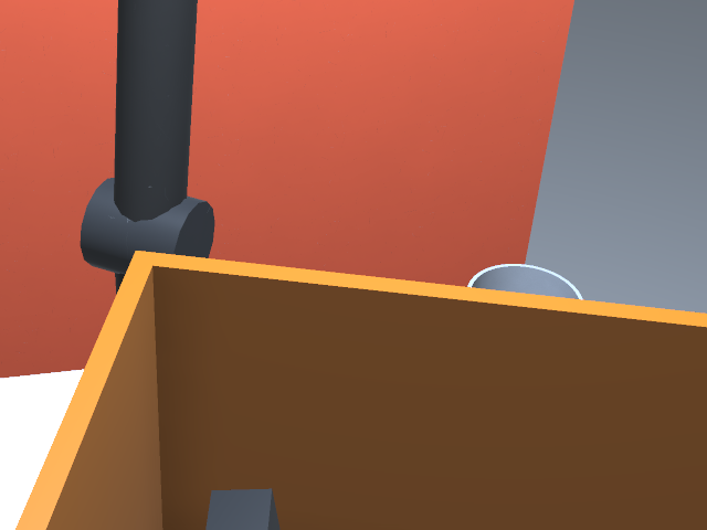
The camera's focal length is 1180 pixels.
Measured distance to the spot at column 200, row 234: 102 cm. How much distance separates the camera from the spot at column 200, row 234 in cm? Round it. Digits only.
102
